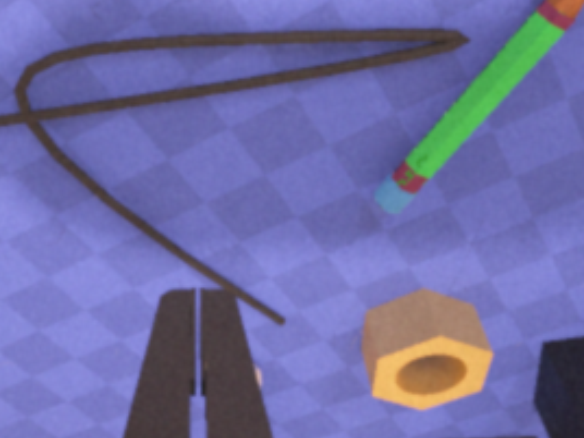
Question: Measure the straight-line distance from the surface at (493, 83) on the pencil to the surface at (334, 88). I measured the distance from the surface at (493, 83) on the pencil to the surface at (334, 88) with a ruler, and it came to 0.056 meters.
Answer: 0.056 meters

